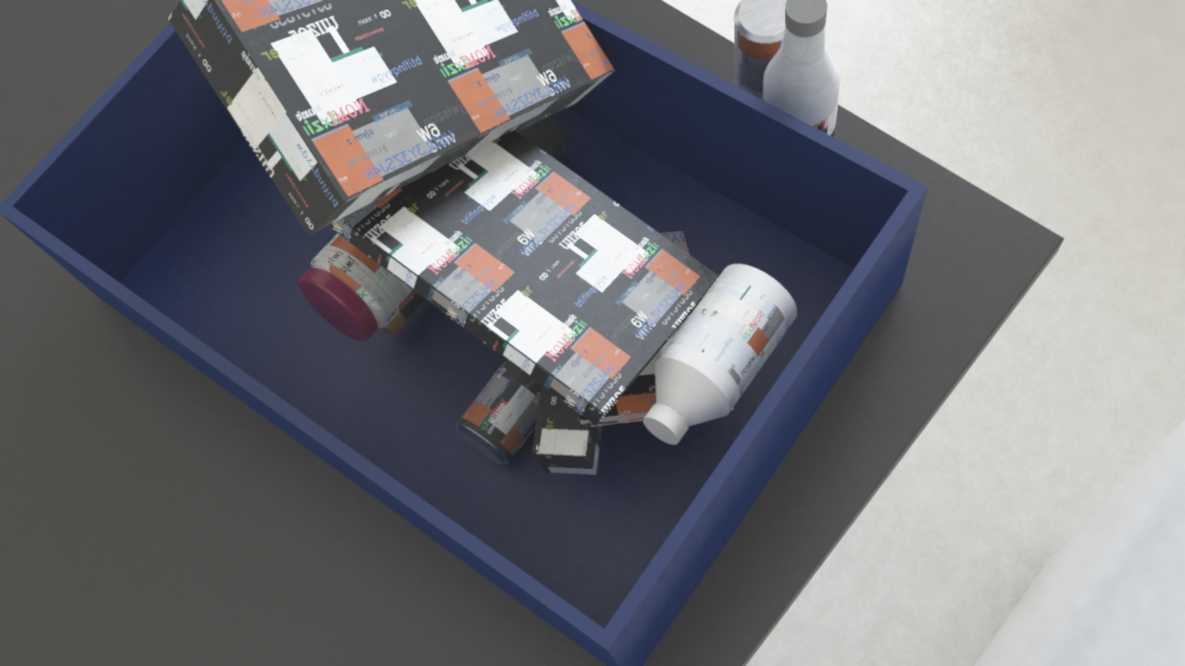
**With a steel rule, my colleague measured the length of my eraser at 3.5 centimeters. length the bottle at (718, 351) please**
About 14.4 centimeters.

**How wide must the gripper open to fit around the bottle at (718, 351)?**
About 6.3 centimeters.

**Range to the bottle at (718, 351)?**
About 89.1 centimeters.

